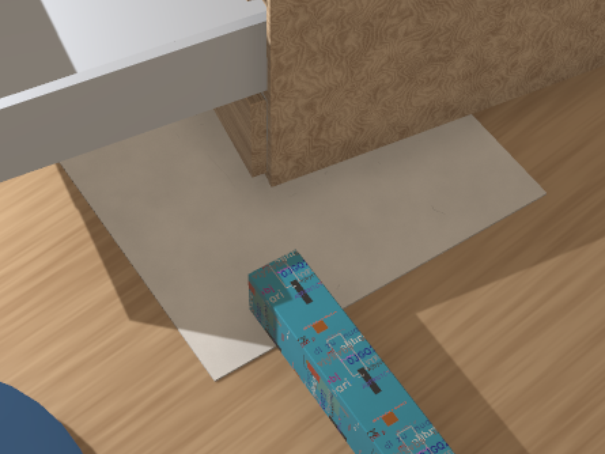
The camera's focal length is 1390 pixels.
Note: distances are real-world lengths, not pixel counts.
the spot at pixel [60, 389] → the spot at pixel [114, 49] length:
23.5 cm
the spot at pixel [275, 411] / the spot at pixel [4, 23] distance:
33 cm
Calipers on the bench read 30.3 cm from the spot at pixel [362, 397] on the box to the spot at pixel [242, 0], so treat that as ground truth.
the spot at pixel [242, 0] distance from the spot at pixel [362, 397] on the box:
30.3 cm
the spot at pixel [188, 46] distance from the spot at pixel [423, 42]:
17.8 cm
